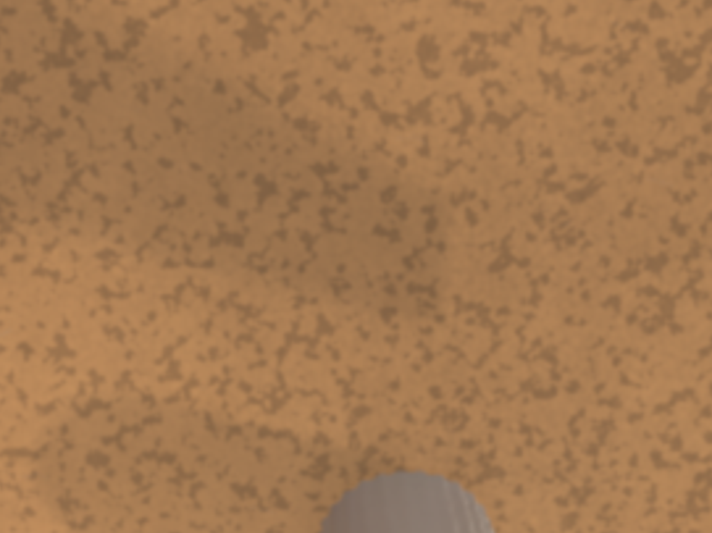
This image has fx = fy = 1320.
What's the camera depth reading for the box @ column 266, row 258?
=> ~138 millimeters
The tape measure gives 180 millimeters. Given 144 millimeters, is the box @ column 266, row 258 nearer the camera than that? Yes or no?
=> no
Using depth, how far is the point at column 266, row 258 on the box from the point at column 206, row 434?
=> ~29 millimeters
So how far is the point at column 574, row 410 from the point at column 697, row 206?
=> ~34 millimeters
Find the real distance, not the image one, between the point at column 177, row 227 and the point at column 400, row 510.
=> ~50 millimeters
